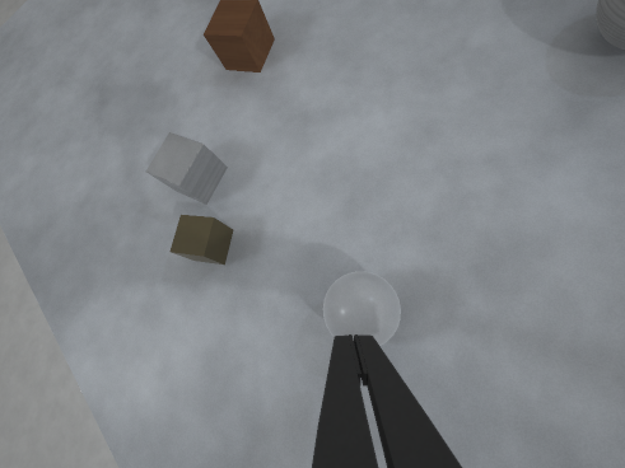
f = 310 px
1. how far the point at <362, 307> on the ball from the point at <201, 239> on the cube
Somewhere around 10.9 centimeters.
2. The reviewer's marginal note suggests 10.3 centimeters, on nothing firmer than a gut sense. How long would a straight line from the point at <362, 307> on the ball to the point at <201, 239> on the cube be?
Roughly 10.9 centimeters in a straight line.
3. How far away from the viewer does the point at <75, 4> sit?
Depth: 36.9 centimeters.
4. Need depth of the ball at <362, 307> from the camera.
It's 14.4 centimeters away.
